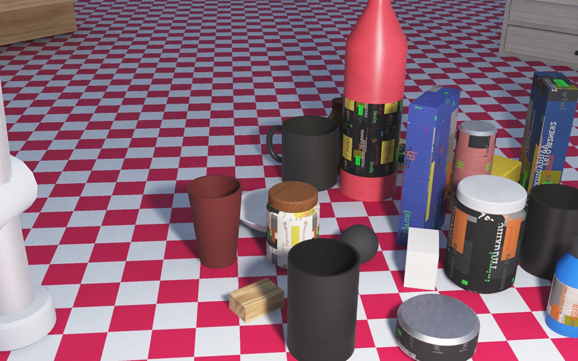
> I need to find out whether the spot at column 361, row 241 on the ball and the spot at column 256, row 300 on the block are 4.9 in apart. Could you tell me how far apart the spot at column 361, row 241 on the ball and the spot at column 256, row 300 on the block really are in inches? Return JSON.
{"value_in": 6.3}
